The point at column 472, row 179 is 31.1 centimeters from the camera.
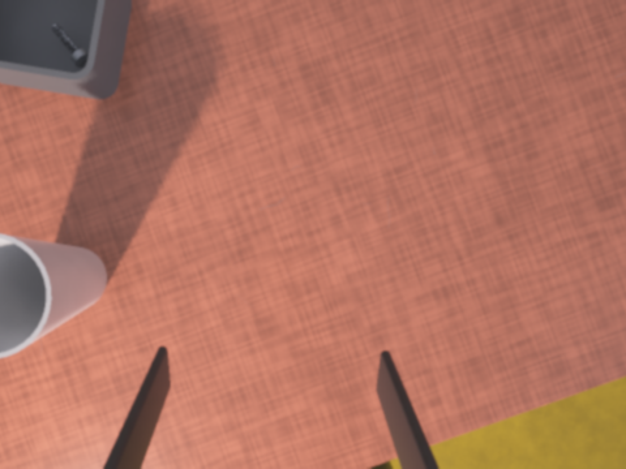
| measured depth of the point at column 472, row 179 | 31.1 centimeters |
